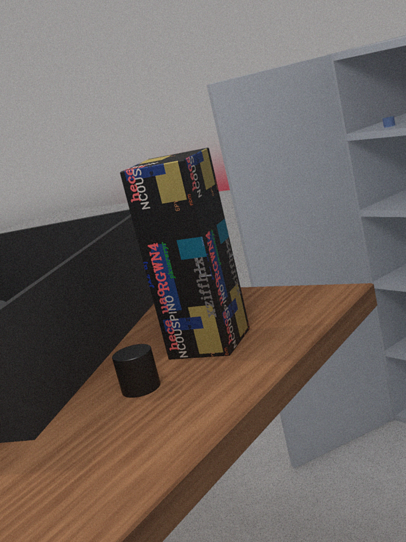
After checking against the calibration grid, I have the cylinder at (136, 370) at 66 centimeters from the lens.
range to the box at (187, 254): 69.1 centimeters.
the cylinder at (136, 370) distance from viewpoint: 66 centimeters.
